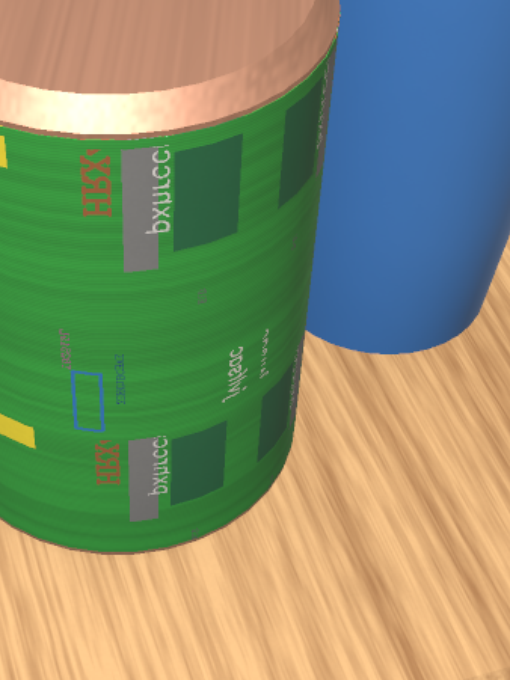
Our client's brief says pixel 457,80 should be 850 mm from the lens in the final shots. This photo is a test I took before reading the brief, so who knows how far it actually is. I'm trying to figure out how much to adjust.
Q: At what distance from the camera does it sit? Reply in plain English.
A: The depth is 252 mm.
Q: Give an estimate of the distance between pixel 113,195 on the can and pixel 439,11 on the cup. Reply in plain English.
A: Approximately 74 mm.
